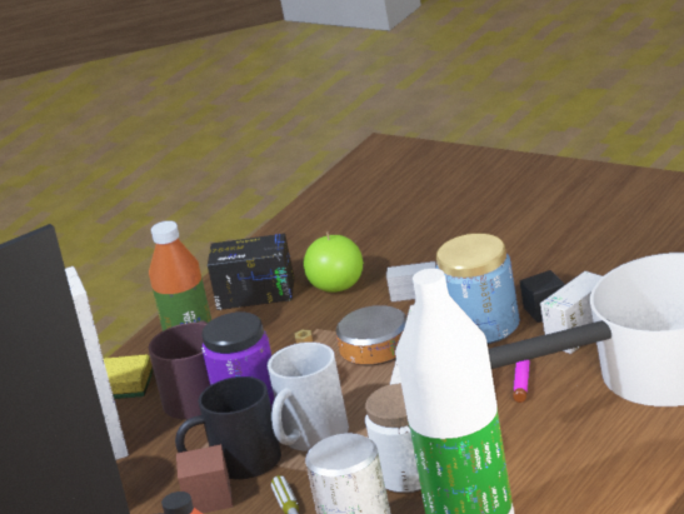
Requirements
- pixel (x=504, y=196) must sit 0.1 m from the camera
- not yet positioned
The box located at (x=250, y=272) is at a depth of 2.9 m.
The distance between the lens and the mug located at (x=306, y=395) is 2.6 m.
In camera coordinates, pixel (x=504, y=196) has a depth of 3 m.
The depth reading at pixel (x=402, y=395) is 2.5 m.
